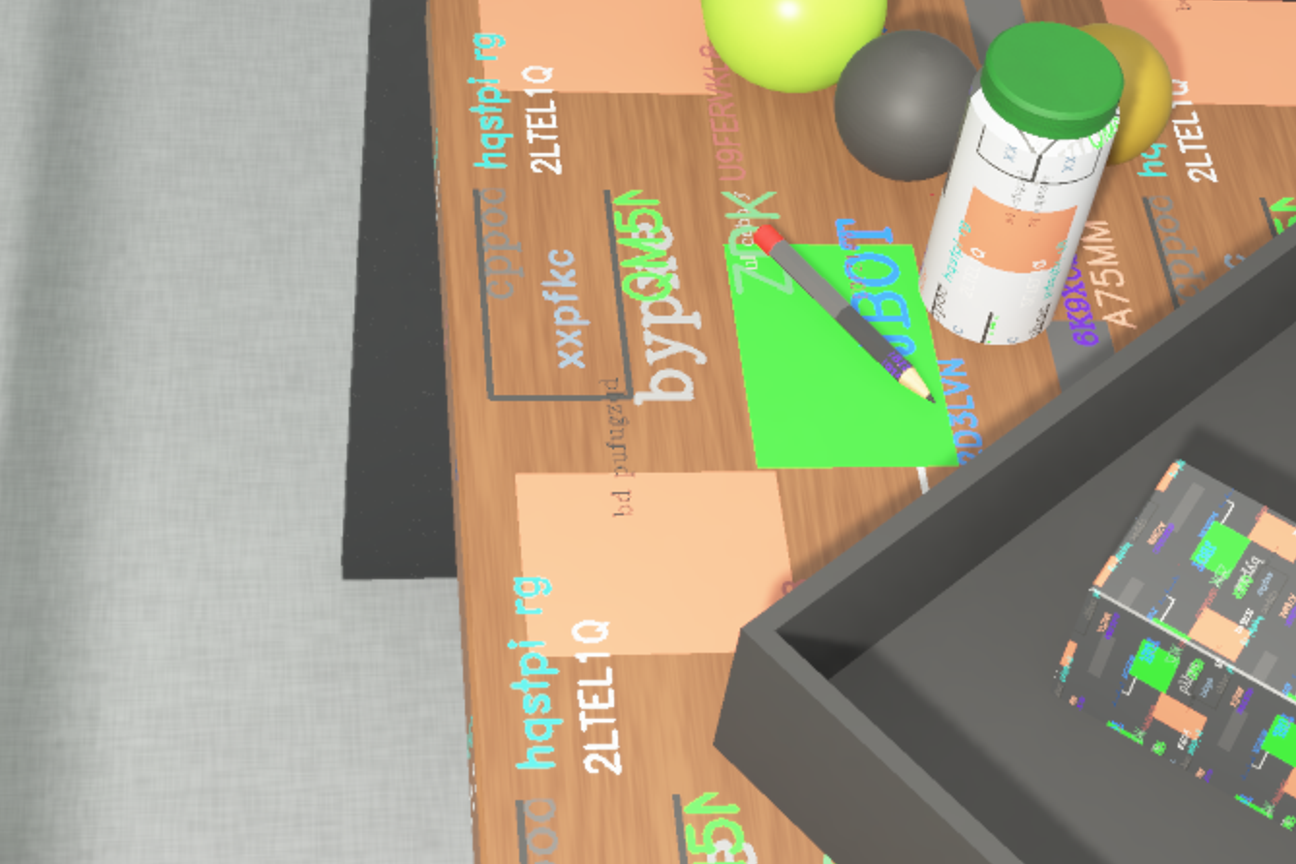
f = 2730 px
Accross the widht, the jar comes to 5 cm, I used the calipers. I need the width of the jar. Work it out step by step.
Actual span ≈ 5.0 cm (from the question)
Answer: 5.0 cm
